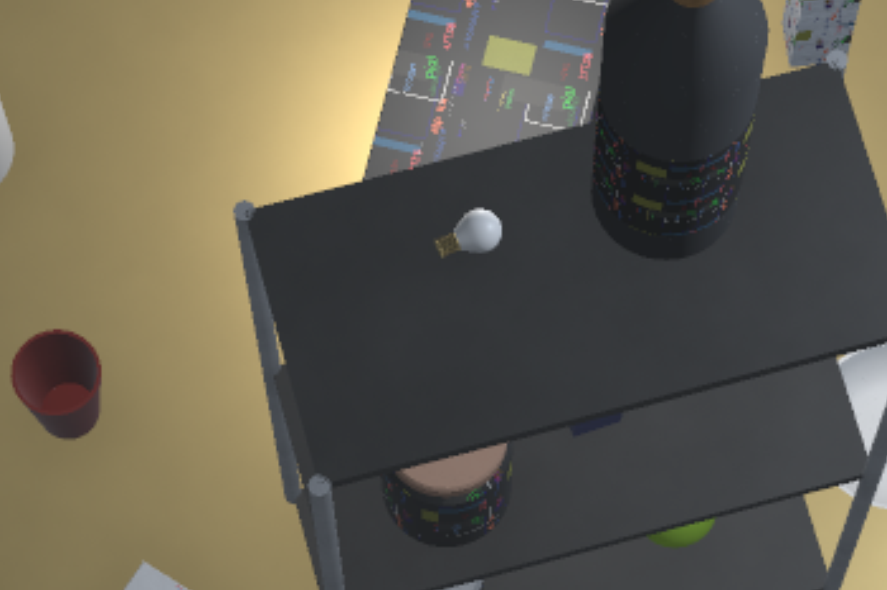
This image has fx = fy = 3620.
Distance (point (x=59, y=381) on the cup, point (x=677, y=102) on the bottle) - 0.93 metres
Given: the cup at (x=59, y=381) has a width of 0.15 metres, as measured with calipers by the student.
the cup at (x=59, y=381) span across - 0.15 metres
